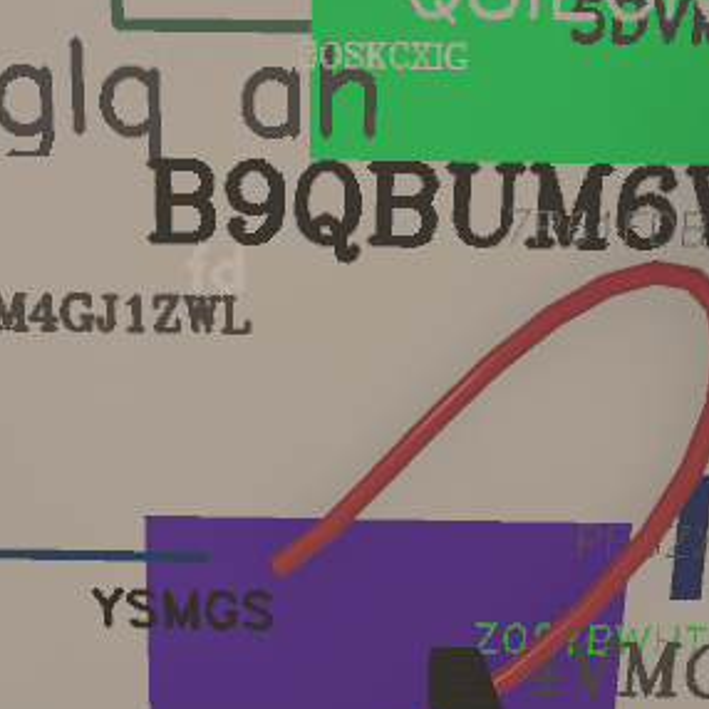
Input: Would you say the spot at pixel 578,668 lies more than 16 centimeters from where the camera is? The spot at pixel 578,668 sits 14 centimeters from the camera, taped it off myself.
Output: No.
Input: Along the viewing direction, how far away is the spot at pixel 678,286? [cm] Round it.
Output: 13 centimeters.
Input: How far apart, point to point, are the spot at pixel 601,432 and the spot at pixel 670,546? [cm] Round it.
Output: 2 centimeters.
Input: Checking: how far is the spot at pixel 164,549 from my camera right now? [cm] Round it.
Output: 13 centimeters.
